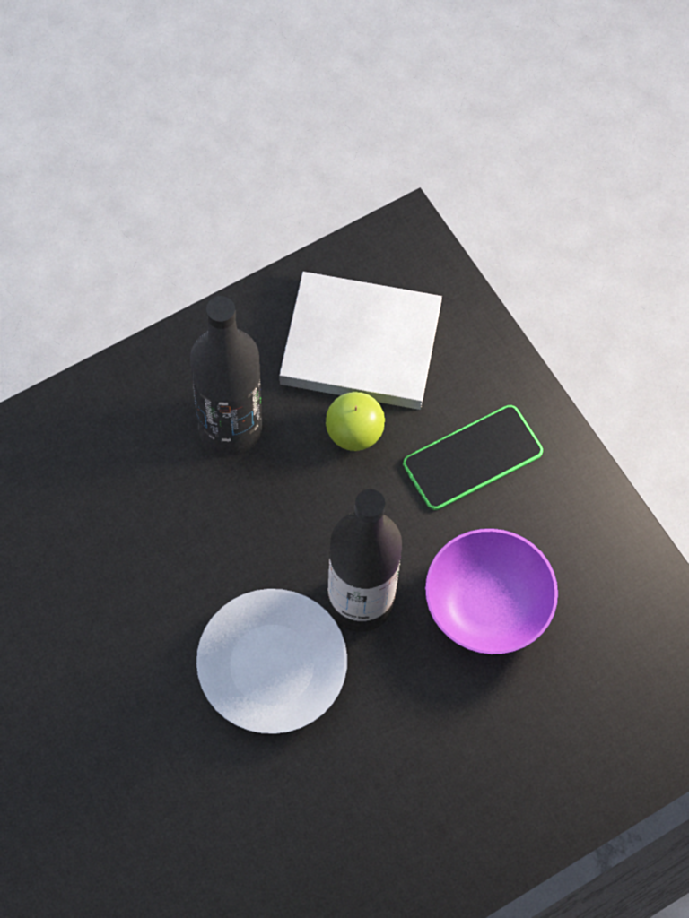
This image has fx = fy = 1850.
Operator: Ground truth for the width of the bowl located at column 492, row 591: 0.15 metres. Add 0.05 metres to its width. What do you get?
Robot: That comes to 0.2 metres.
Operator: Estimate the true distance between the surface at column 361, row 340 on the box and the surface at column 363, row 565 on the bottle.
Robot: I get 0.4 metres.
